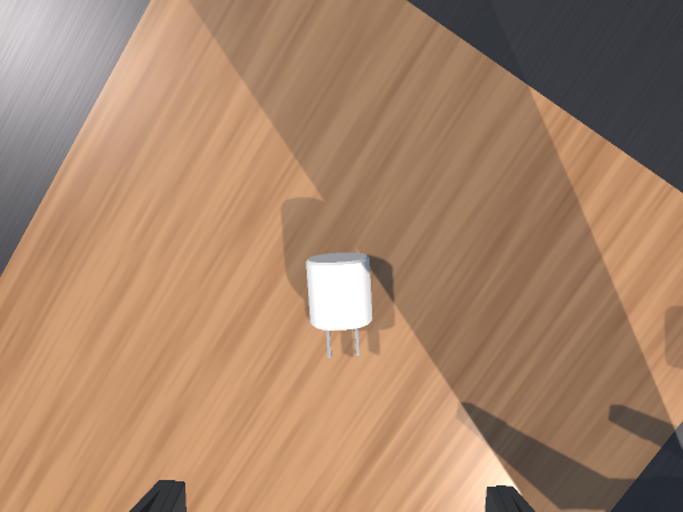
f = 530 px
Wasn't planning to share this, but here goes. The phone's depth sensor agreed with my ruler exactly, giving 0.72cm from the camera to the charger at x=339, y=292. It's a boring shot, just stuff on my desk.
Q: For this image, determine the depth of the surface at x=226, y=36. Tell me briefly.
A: About 22.7cm.
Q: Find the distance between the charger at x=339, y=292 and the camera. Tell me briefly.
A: I think there's been a mix-up: it looks like 22.1cm, not 0.72cm.
